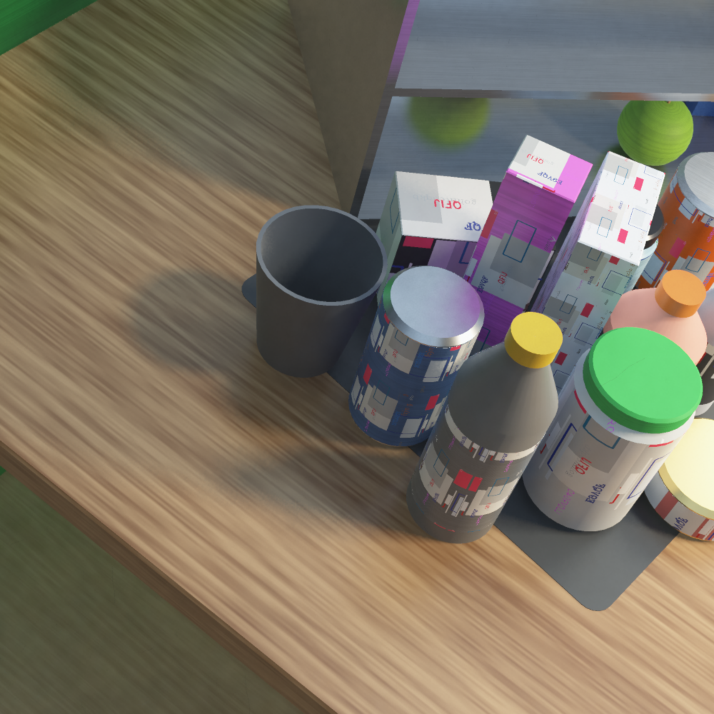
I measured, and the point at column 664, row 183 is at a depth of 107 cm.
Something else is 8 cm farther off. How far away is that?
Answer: That comes to 115 cm.
